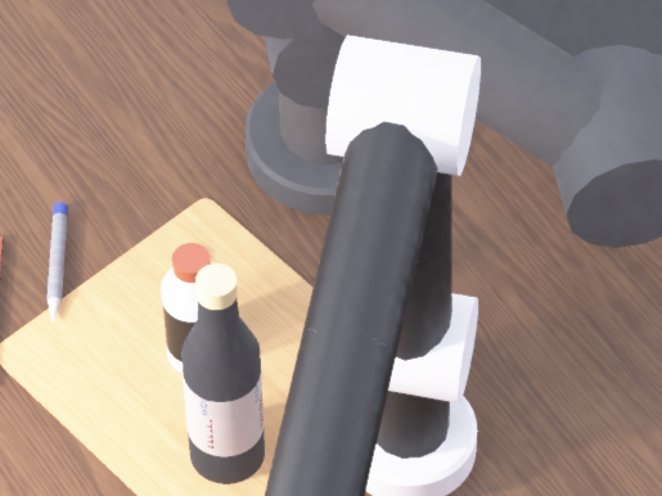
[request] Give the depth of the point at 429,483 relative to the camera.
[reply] 7.9 feet.
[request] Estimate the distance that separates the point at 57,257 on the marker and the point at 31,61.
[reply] 0.8 feet.
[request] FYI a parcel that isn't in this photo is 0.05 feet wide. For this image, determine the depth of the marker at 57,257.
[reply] 8.4 feet.
